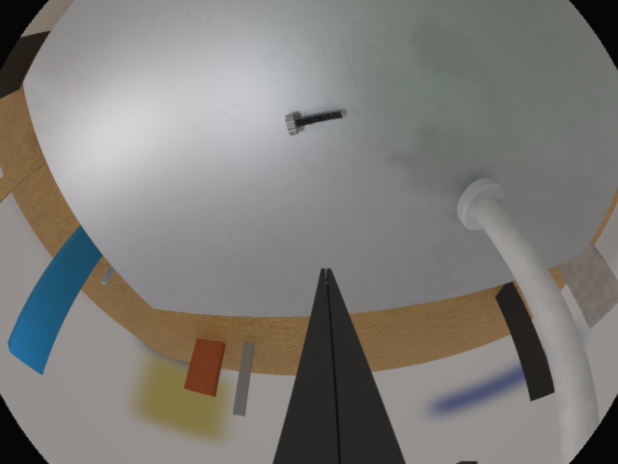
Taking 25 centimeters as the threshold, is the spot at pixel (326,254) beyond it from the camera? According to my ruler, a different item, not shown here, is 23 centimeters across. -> yes
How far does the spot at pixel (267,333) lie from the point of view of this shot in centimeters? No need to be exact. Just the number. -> 220
